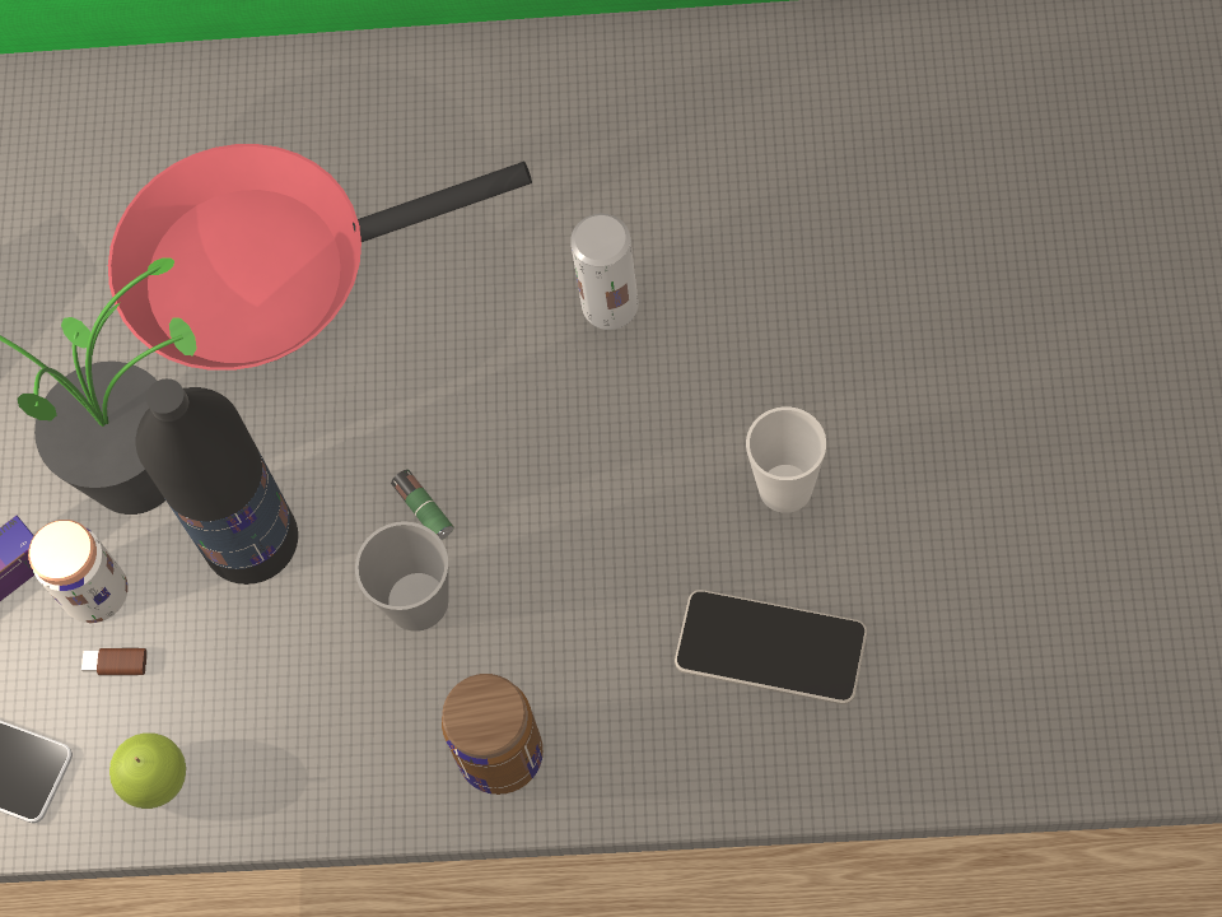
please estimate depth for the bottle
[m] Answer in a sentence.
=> The camera is separated from the bottle by 1.82 m.
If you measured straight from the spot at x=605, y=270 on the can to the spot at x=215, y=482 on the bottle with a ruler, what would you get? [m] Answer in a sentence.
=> Between the spot at x=605, y=270 on the can and the spot at x=215, y=482 on the bottle, the distance is 0.4 m.
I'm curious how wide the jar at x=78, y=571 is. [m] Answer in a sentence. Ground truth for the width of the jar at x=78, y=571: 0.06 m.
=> Measured across, the jar at x=78, y=571 comes to 0.06 m.
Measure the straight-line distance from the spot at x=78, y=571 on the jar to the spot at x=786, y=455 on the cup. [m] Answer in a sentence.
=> The Euclidean distance from the spot at x=78, y=571 on the jar to the spot at x=786, y=455 on the cup measures 0.64 m.
